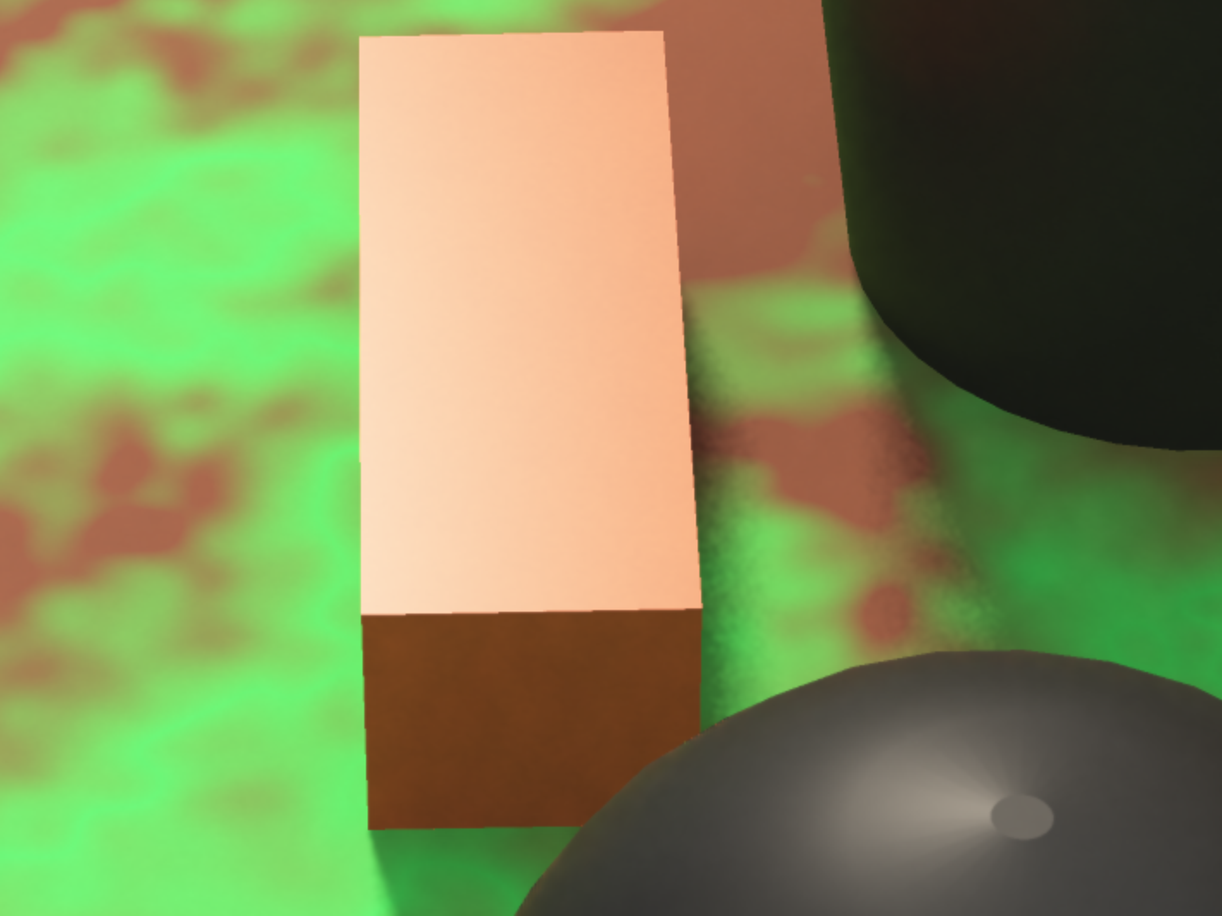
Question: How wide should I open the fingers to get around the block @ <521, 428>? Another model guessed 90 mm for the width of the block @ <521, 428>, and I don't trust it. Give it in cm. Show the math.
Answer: Distance from the camera ≈ 42.6 cm
Edge pixels: (360, 433), (689, 426)
Span in the image = √((689 - 360)² + (433 - 426)²) = 329 px
Focal length ≈ 6010 px
Physical span = distance from the camera · span in the image / focal length = 42.6 · 329 / 6010 = 2.3 cm
